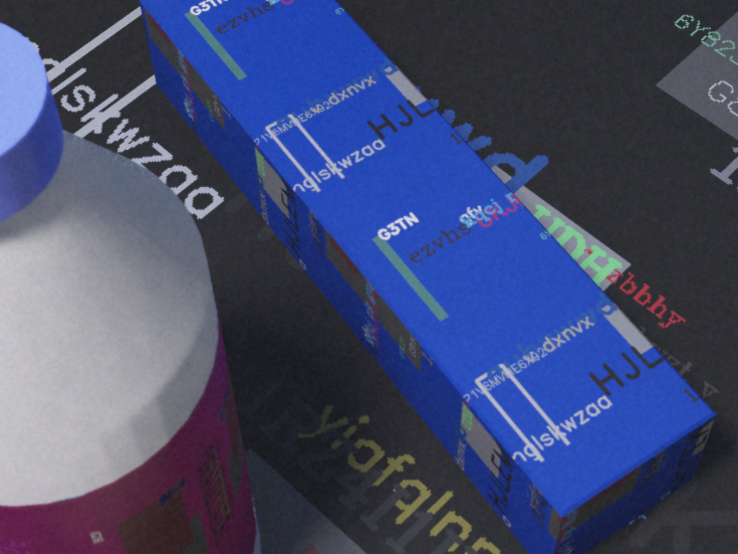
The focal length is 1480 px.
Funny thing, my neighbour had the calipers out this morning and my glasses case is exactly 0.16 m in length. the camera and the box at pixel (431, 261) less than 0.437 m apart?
yes

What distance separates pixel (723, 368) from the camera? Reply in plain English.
The distance from the camera to pixel (723, 368) is 0.377 m.

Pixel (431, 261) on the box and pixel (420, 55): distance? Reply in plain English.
A straight line from pixel (431, 261) on the box to pixel (420, 55) would be 0.103 m long.

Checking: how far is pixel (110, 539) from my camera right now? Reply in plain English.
Along the camera's viewing axis, pixel (110, 539) is 0.268 m out.

